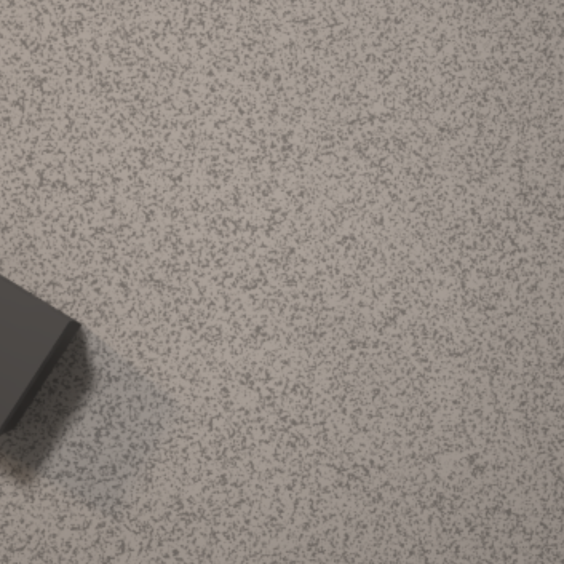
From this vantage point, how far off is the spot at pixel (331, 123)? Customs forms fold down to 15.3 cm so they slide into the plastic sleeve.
Roughly 36.6 cm
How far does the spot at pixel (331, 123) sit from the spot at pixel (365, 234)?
Roughly 5.6 cm
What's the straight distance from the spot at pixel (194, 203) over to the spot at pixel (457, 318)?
Roughly 13.9 cm
